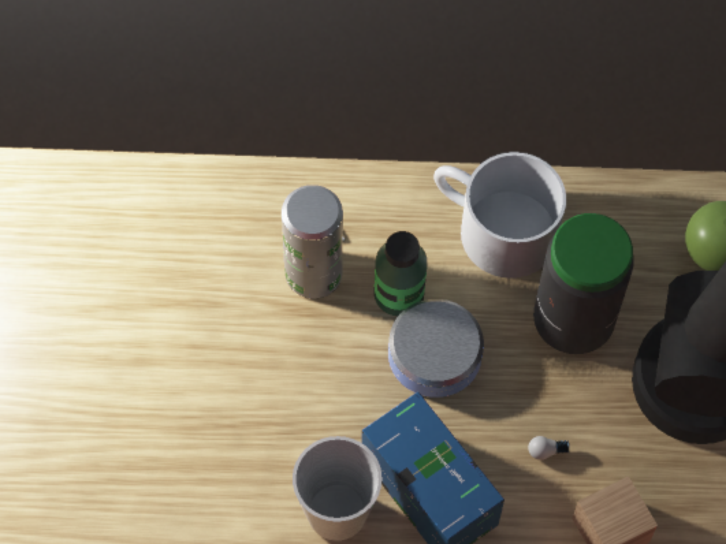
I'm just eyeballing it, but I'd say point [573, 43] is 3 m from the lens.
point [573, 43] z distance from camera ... 2.3 m
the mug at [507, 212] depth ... 1.9 m
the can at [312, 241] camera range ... 1.8 m
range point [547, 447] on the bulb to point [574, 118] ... 0.7 m
